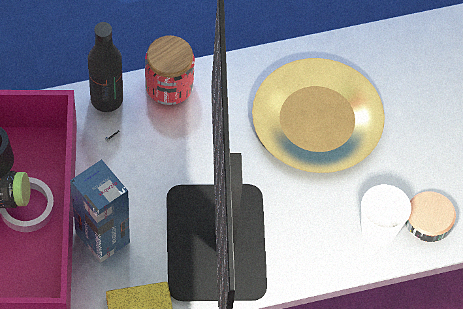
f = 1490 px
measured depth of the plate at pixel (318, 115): 271 cm
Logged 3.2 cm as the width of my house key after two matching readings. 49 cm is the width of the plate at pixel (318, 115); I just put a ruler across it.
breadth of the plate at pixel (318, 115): 49 cm
